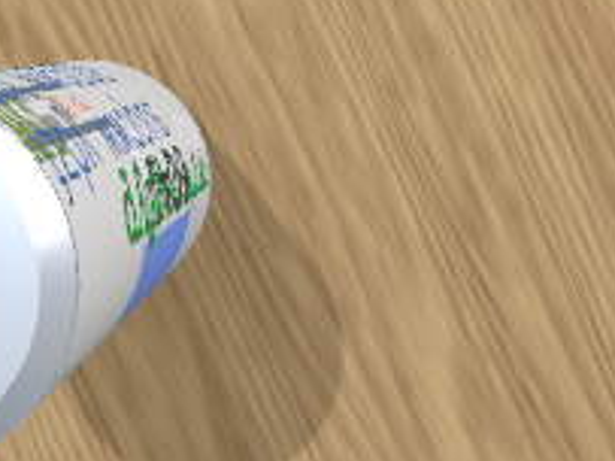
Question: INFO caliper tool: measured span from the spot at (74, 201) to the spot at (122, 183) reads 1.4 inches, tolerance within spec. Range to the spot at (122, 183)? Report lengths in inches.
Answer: 10.2 inches

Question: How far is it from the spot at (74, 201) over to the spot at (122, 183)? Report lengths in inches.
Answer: 1.4 inches

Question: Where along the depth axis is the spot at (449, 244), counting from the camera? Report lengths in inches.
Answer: 14.3 inches

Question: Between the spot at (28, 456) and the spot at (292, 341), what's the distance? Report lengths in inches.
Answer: 3 inches

